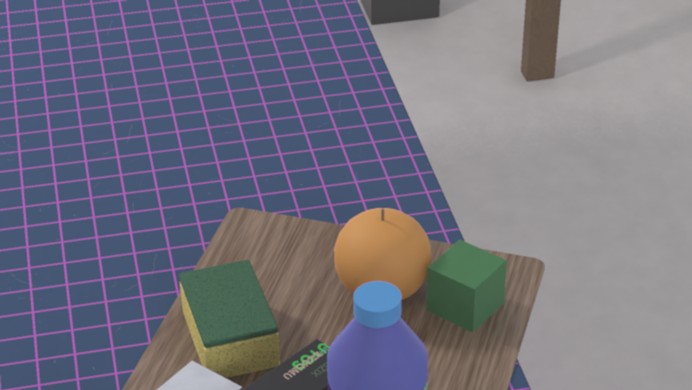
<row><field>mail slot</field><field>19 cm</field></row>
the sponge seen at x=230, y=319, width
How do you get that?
Depth ≈ 113.4 cm
Opposite edges: (189, 328), (270, 310)
Size in the image = √((270 − 189)² + (328 − 310)²) = 83 px
Focal length ≈ 1510 px
Physical size = depth × size in the image ÷ focal length = 113.4 × 83 ÷ 1510 = 6.2 cm
